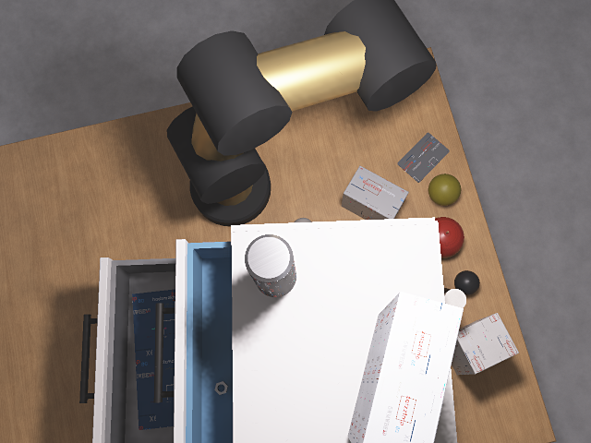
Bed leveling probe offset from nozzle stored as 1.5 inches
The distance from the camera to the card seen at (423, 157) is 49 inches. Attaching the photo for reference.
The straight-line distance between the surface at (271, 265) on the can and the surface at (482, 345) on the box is 18 inches.
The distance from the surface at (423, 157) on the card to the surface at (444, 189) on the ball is 4 inches.
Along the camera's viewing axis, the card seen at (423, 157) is 49 inches out.
